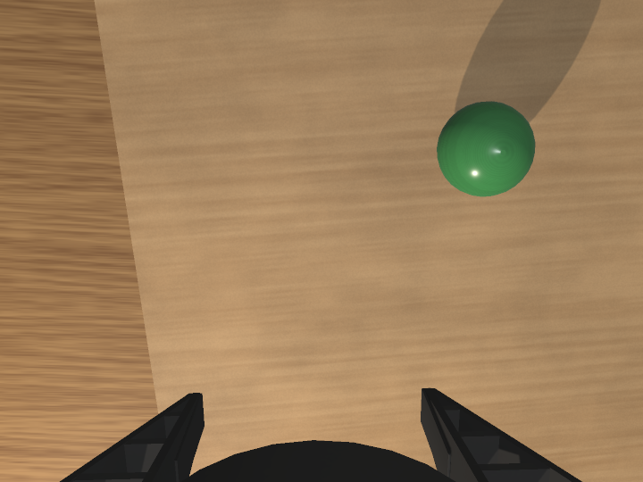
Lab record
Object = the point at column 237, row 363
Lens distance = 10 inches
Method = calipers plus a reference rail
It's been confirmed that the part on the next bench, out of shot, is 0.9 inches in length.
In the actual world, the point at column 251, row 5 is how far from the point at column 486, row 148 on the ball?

I get 4.4 inches.

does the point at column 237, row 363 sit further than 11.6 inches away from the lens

No.

